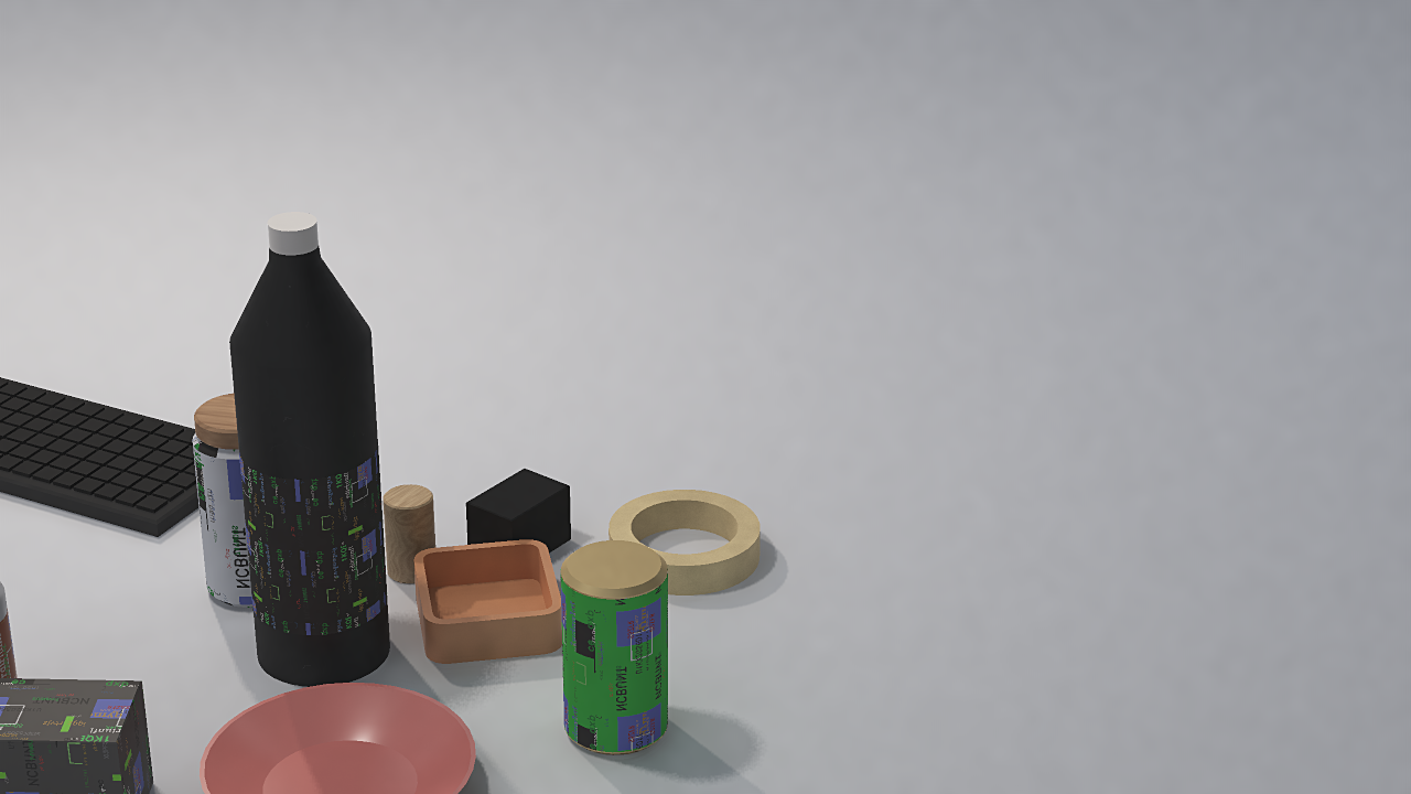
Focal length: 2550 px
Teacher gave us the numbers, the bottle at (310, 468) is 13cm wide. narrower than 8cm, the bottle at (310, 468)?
no

